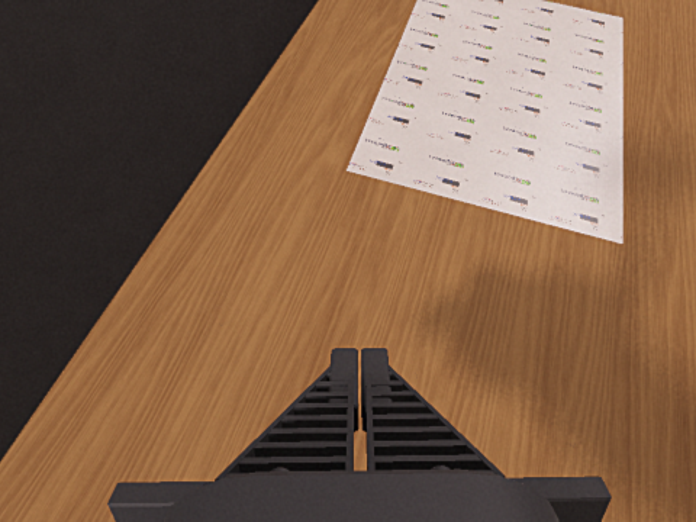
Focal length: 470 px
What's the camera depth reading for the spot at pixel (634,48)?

0.453 m

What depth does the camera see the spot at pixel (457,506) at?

0.086 m

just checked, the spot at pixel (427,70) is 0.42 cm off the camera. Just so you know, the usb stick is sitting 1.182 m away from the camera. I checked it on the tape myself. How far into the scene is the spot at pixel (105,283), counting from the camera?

0.792 m

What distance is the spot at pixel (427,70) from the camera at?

That 0.42 cm doesn't fit this picture. I'd estimate 0.423 m.

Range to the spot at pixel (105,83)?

0.655 m

